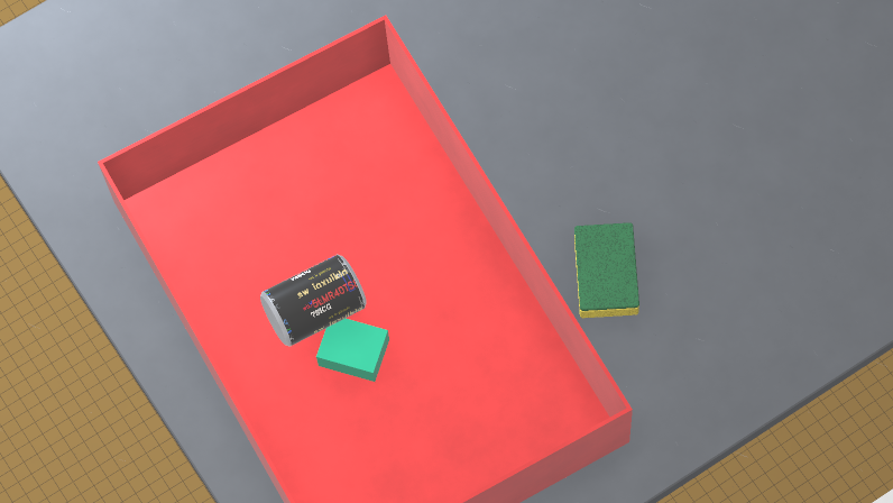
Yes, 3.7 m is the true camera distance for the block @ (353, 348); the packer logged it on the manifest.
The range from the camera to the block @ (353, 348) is 3.7 m.
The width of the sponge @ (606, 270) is 0.1 m.
